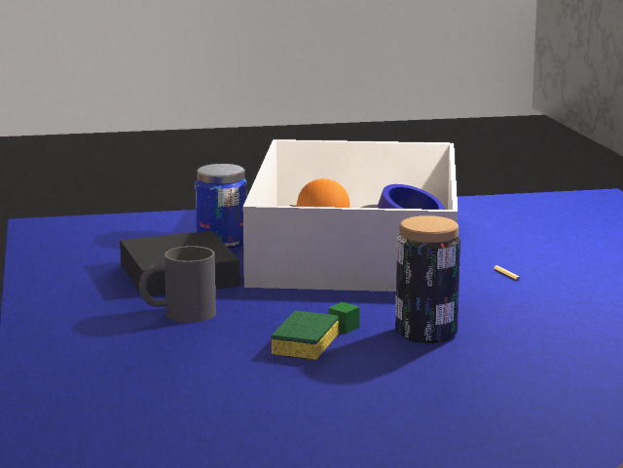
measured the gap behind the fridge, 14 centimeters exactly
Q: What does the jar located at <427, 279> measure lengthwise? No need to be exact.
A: 16 centimeters
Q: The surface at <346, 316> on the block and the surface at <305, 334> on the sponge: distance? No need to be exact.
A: 9 centimeters
